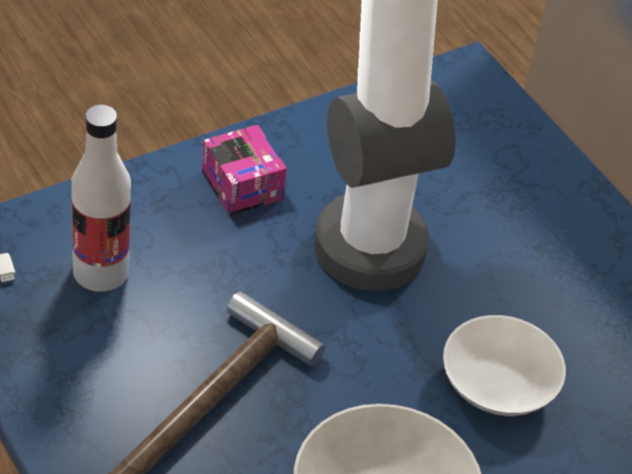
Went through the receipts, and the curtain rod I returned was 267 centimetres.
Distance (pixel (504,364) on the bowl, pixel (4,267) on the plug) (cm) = 54
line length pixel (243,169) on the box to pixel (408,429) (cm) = 37
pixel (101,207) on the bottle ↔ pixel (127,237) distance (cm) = 7
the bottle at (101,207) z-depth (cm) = 169
